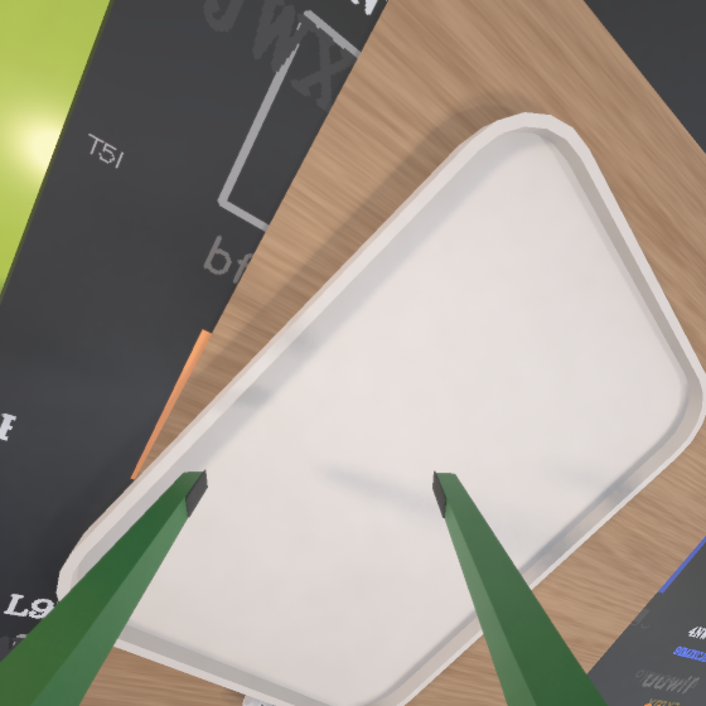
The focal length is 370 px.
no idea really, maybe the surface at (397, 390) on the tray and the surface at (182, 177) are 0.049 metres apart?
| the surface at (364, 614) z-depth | 0.213 metres. |
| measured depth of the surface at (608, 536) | 0.247 metres. |
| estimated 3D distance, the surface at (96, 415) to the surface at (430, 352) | 0.144 metres. |
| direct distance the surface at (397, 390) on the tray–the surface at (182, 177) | 0.122 metres. |
